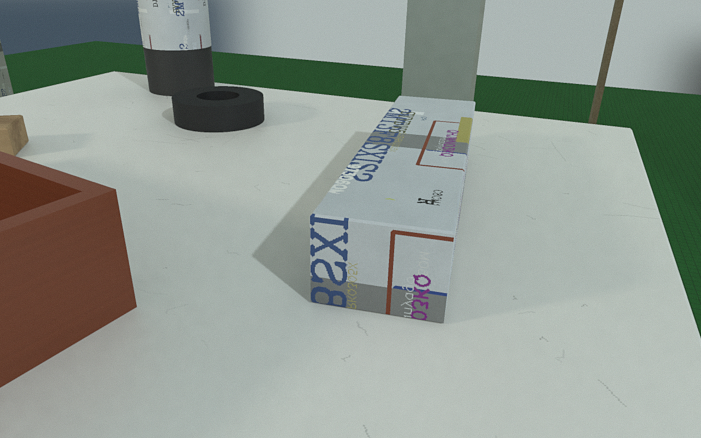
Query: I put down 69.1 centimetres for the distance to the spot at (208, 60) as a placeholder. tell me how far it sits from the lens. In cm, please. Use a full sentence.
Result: The spot at (208, 60) sits 49.4 centimetres from the camera.
